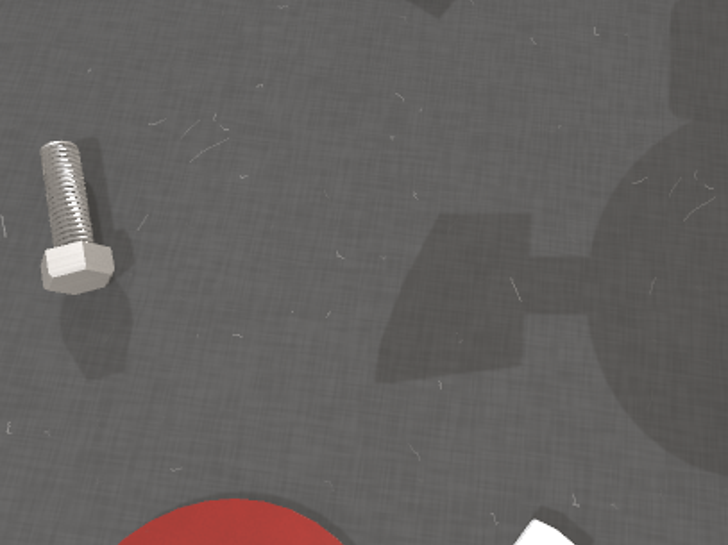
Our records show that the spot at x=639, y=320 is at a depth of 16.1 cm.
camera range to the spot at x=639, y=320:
16.1 cm
